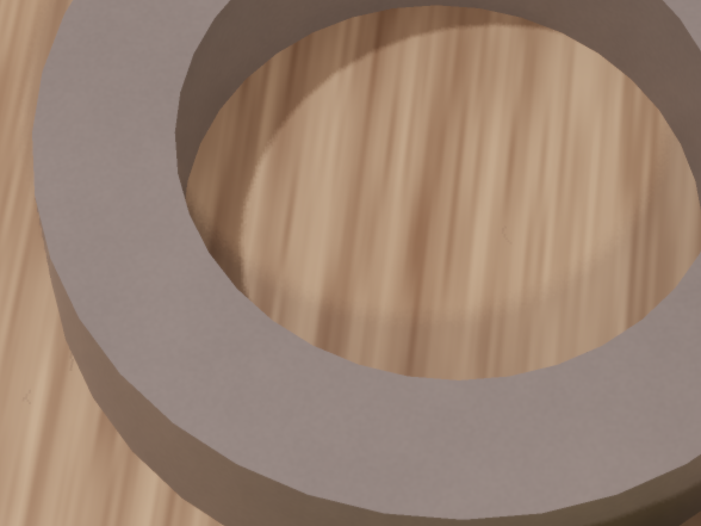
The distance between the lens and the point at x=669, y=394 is 0.324 meters.
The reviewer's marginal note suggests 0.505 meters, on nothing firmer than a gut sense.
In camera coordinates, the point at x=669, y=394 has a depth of 0.324 meters.
